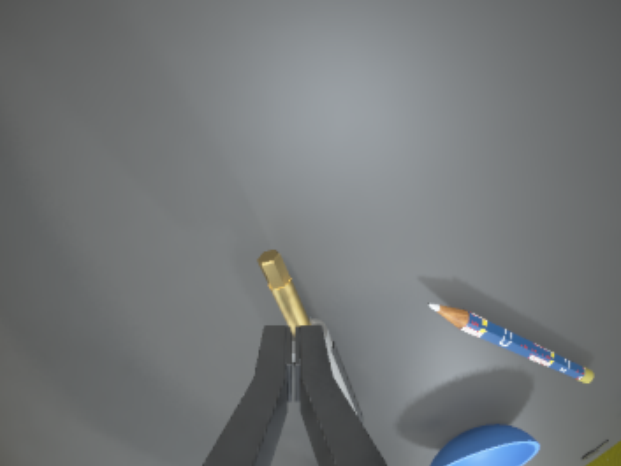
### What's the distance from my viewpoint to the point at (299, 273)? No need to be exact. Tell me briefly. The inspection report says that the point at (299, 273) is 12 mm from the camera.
About 12 centimeters, going by the photo. Is 12 mm a typo?

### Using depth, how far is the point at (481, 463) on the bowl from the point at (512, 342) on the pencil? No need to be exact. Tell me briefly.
Somewhere around 15 centimeters.

